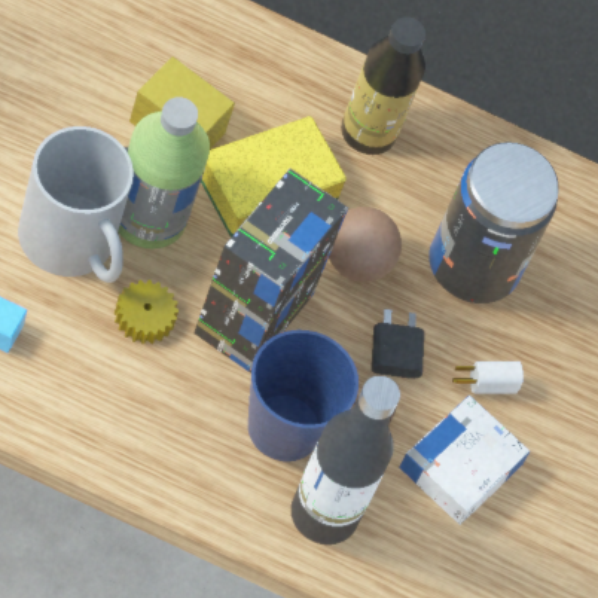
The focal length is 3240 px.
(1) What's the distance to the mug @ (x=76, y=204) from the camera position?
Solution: 2.84 m.
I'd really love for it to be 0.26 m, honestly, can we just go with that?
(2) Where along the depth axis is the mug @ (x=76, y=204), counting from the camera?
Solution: 2.84 m.
